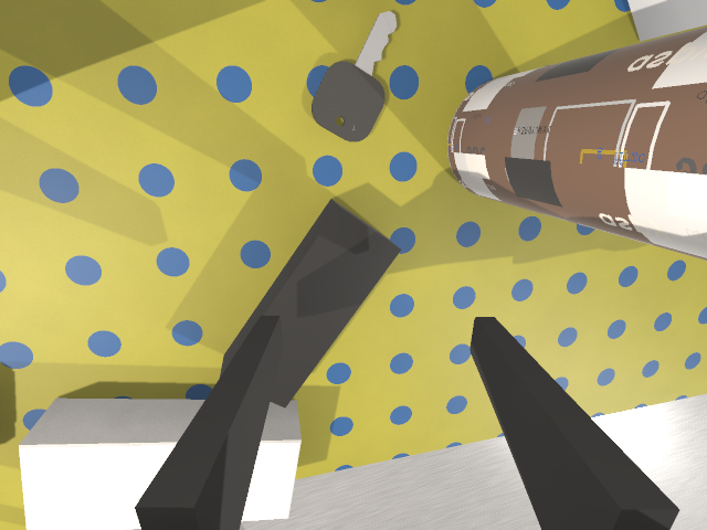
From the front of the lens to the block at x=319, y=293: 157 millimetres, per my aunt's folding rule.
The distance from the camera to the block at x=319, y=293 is 157 millimetres.
